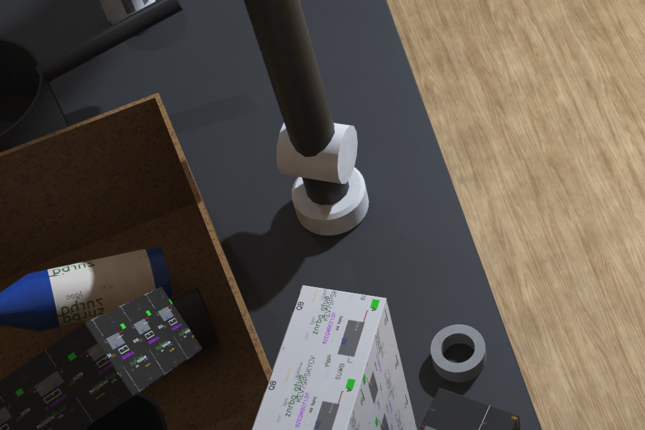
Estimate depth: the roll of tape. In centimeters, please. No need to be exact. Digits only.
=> 112
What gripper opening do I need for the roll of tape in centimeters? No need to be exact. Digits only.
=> 5
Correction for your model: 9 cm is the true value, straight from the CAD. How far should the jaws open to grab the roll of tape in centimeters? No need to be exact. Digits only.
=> 9
